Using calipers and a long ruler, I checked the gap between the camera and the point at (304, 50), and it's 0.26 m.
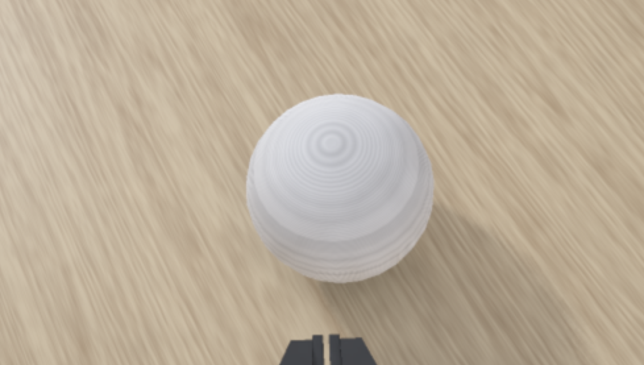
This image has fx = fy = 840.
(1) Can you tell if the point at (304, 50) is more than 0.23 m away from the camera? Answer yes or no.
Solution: Yes.
